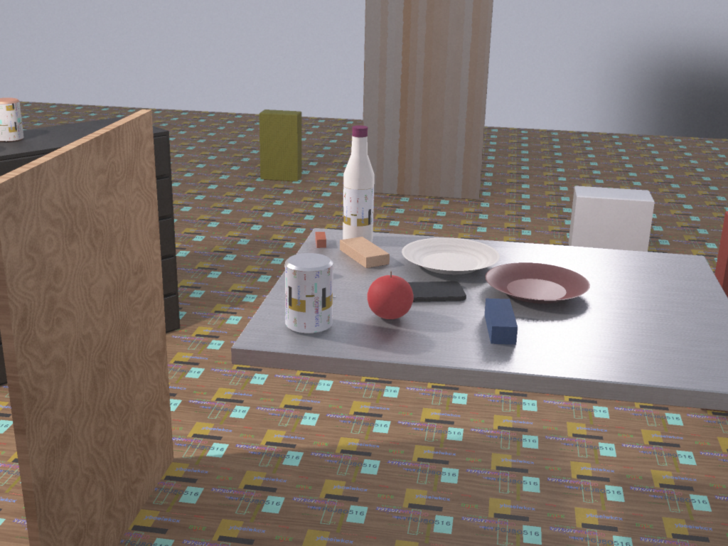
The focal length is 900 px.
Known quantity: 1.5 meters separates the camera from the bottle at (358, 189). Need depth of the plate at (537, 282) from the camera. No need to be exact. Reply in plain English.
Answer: 1.4 meters.
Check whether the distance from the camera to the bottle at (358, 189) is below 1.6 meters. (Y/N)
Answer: Y.
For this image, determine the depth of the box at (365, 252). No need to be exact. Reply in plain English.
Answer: The depth is 1.5 meters.
